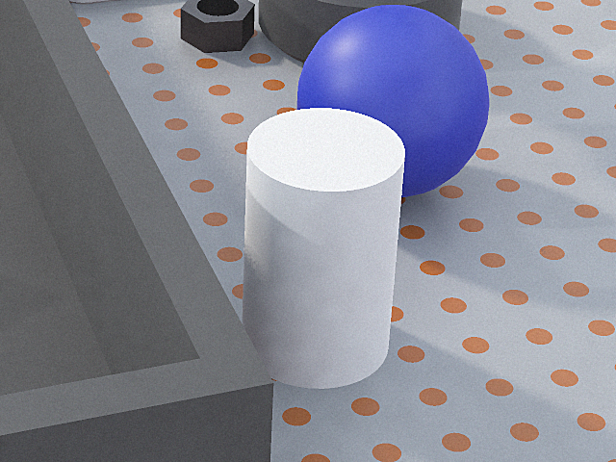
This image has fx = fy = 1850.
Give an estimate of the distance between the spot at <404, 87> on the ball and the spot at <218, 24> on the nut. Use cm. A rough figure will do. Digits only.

14

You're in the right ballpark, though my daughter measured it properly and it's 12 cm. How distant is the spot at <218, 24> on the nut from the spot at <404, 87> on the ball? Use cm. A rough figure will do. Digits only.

12

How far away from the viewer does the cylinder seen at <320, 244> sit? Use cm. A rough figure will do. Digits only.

45

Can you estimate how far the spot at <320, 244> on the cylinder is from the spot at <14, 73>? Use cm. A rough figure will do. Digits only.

14

